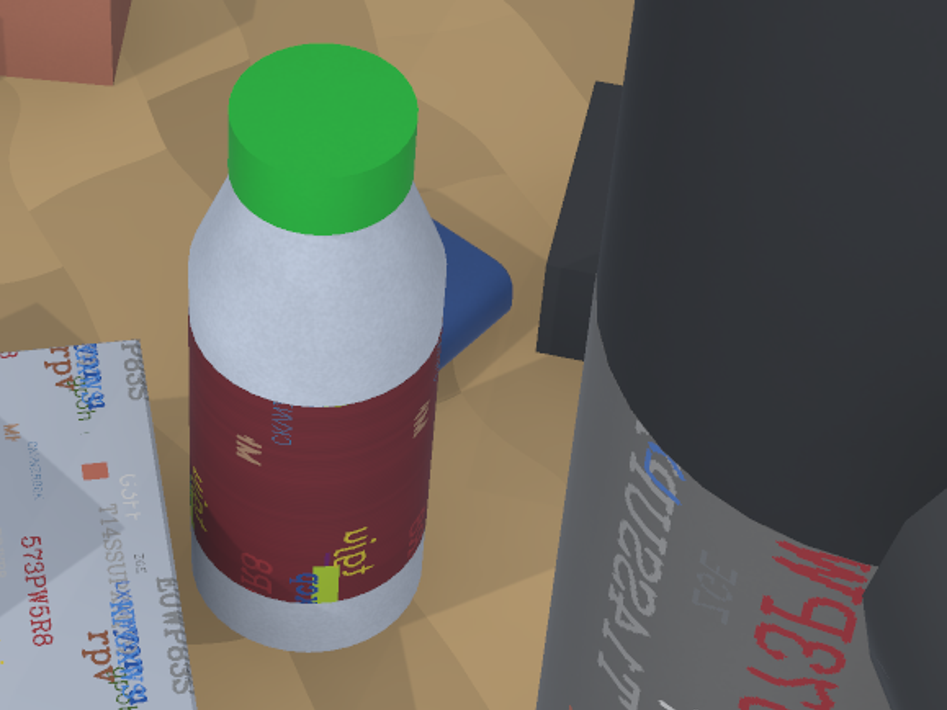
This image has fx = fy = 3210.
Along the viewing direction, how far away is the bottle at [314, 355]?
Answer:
520 millimetres
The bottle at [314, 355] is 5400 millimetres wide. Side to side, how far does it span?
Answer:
5400 millimetres can't be right. It looks like about 42 millimetres.
